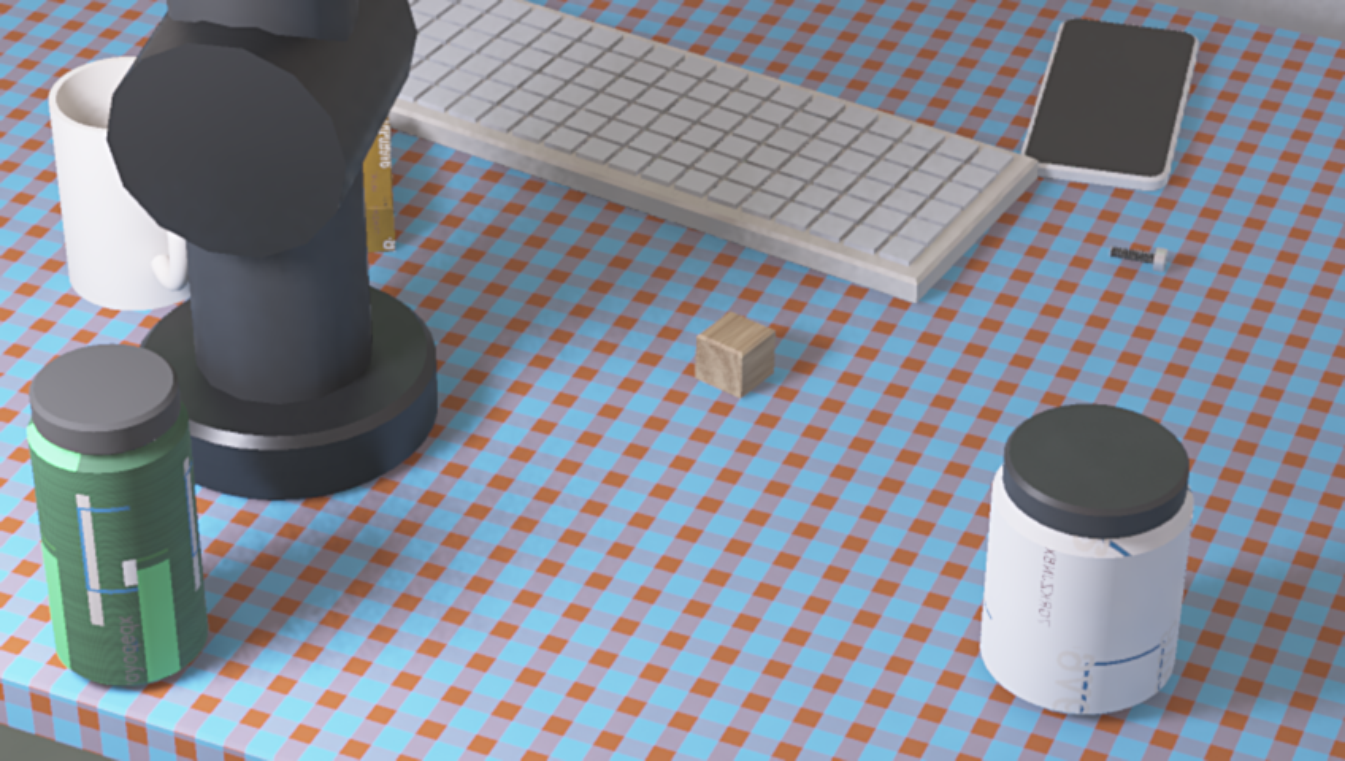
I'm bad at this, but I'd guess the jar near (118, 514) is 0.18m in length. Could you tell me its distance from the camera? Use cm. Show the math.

Physical size ≈ 14.1 cm
Opposite edges: (97, 344), (140, 684)
Size in the image = √((140 − 97)² + (684 − 344)²) = 343 px
Focal length ≈ 3370 px
Distance from the camera = focal length × physical size / size in the image = 3370 × 14.1 / 343 = 138.5 cm
